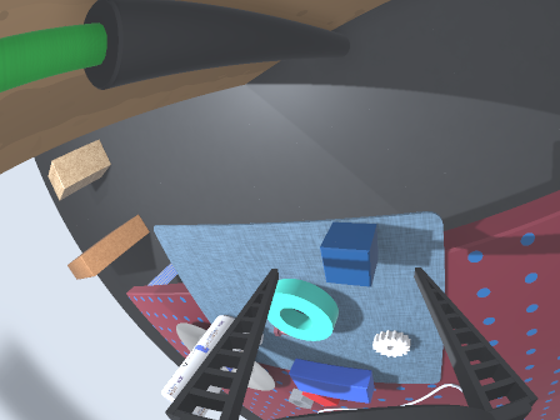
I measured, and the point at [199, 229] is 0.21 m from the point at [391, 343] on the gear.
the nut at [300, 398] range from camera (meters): 0.38
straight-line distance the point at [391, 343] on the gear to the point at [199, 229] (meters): 0.21
